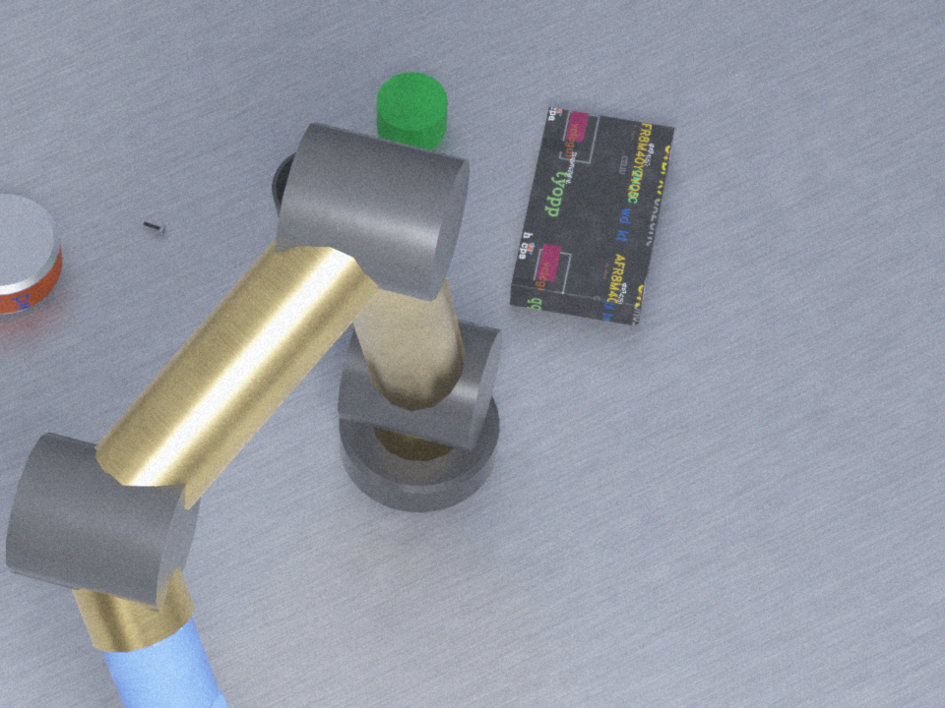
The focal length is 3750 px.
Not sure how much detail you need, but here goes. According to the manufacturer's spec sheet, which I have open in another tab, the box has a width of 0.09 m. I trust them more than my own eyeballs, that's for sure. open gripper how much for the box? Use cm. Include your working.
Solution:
Real size = 9.0 cm (from the question)
Answer: 9.0 cm
